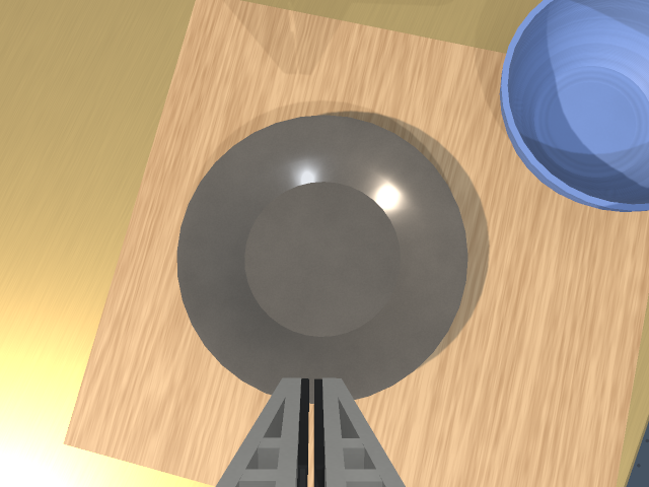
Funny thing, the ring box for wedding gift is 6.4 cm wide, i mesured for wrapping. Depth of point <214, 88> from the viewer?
34.2 cm
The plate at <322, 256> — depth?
31.9 cm
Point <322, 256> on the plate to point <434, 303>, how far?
6.3 cm
